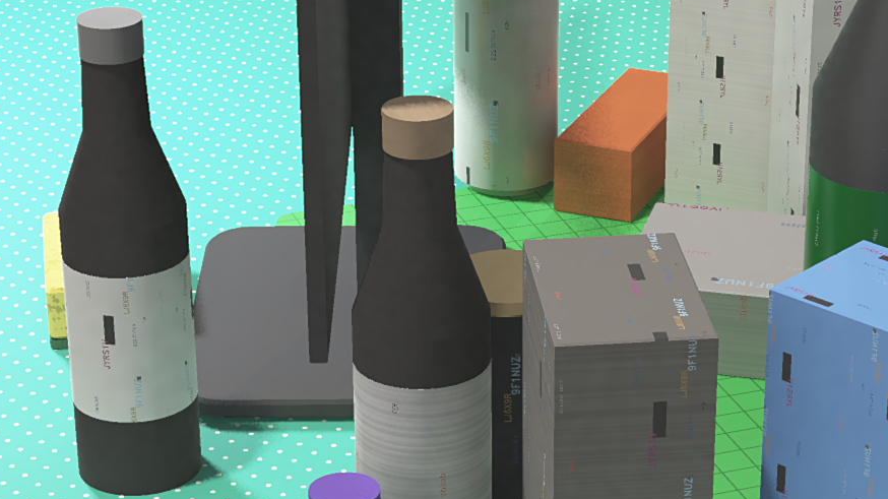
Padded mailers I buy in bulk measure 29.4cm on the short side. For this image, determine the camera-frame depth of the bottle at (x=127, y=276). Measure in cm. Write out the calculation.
Actual span ≈ 5.9 cm
Edges: (61, 256), (188, 246)
Span in pixels = √((188 − 61)² + (256 − 246)²) = 127 px
Focal length ≈ 2740 px
Distance from the camera = focal length × actual span / span in pixels = 2740 × 5.9 / 127 = 127.3 cm
